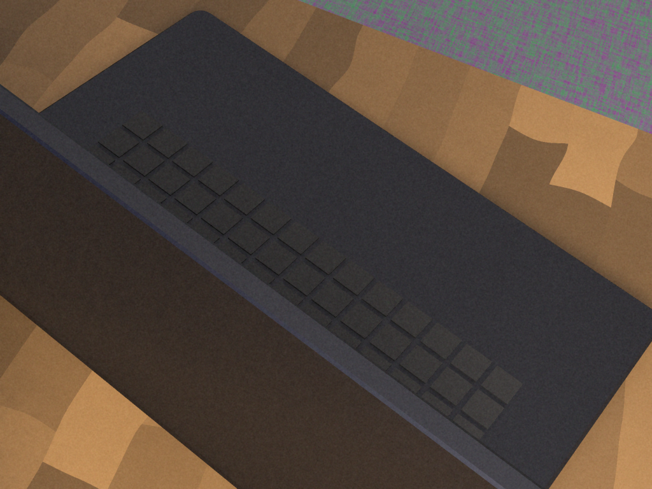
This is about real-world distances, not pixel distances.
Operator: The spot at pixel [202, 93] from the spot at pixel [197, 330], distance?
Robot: 30.3 centimeters
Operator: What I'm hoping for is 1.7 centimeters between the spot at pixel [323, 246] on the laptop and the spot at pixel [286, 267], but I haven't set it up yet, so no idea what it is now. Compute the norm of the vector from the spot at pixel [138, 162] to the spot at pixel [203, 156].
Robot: 3.7 centimeters
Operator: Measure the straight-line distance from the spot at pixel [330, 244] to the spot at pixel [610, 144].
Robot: 21.6 centimeters
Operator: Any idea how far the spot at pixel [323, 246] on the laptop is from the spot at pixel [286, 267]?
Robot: 2.6 centimeters
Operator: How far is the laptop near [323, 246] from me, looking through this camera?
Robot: 58.8 centimeters
